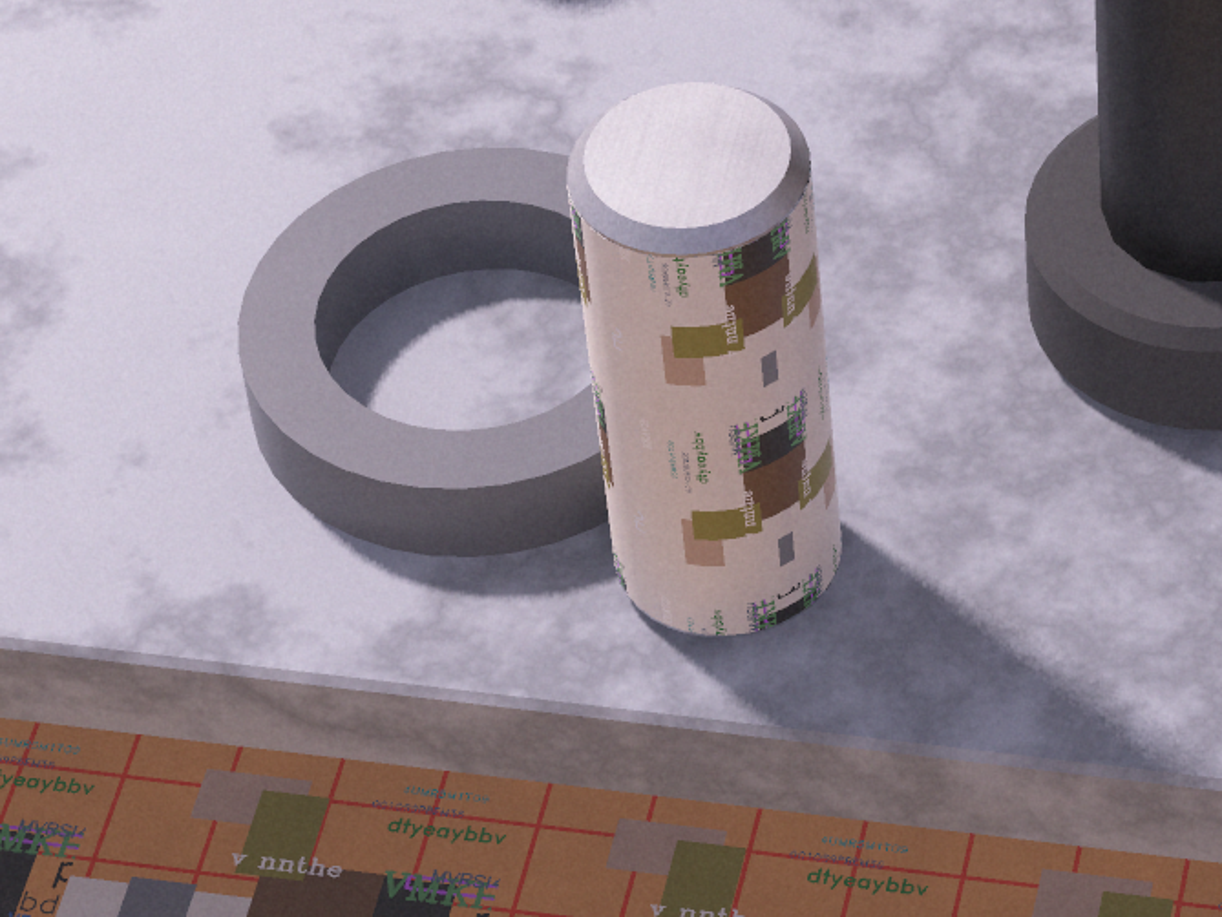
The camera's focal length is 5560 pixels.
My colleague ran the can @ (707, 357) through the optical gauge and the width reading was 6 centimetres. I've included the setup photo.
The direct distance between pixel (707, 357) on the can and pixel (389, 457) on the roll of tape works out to 13 centimetres.
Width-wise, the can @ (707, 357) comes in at 6 centimetres.
